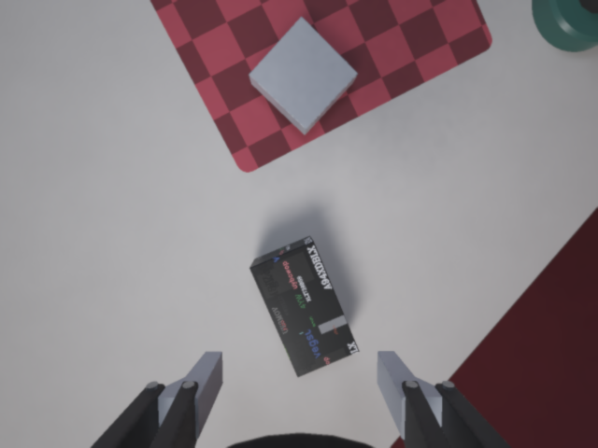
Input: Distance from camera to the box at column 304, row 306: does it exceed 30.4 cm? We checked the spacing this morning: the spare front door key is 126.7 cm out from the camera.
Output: no
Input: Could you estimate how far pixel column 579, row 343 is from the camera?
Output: 40.2 cm
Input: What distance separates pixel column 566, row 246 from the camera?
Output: 52 cm
